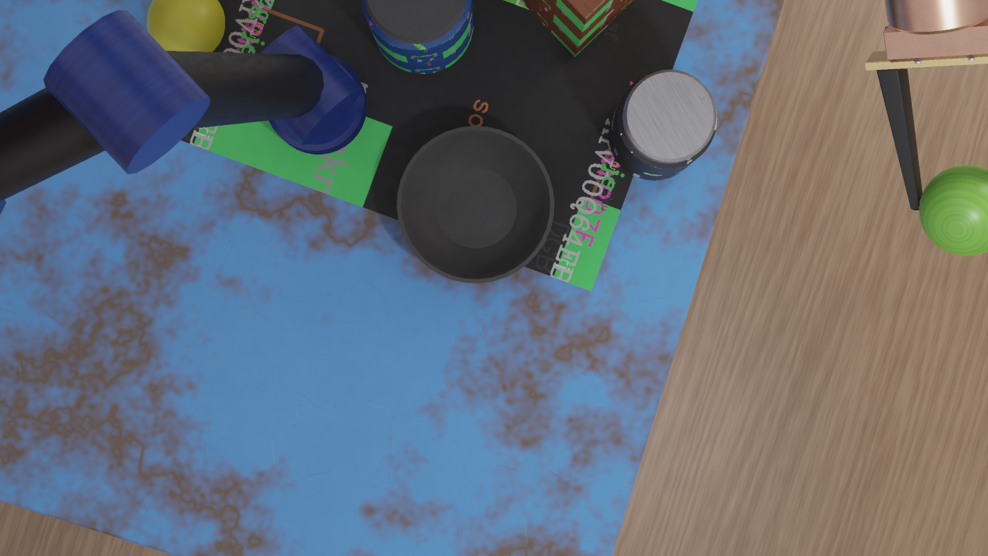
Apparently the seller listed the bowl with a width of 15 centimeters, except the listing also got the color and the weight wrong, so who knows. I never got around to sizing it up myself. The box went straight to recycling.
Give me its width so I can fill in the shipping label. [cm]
11 centimeters
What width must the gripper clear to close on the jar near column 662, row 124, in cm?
7 centimeters
